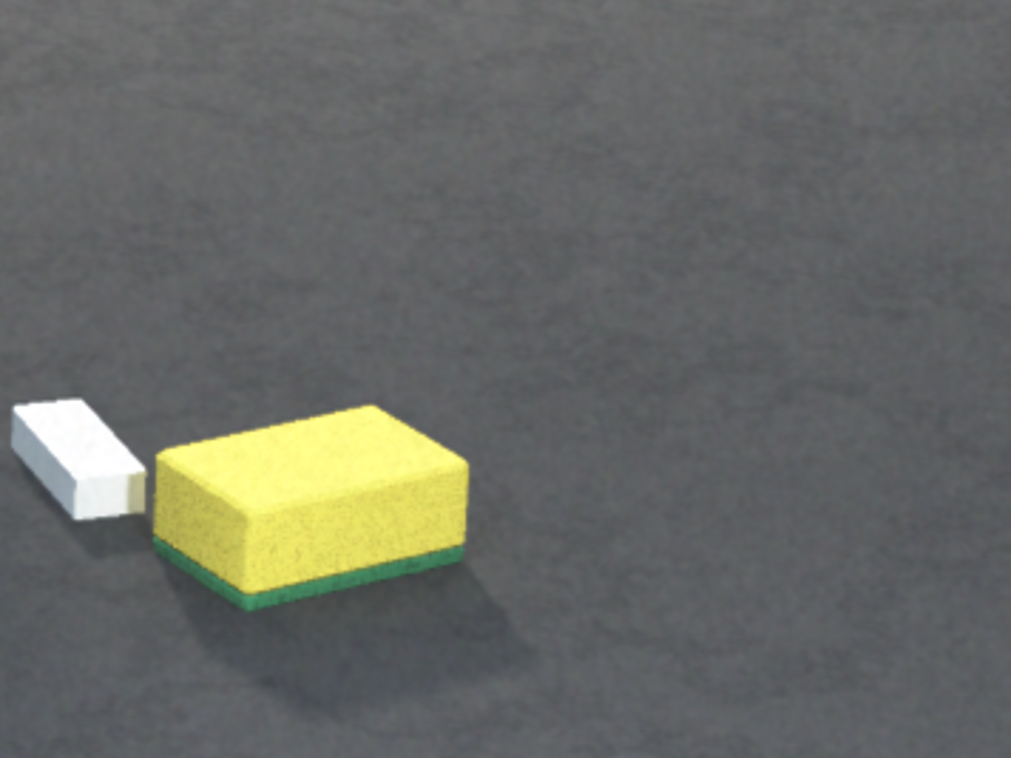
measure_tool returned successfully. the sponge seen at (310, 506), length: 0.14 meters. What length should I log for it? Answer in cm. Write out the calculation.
Real span ≈ 14.0 cm, as given
Answer: 14.0 cm
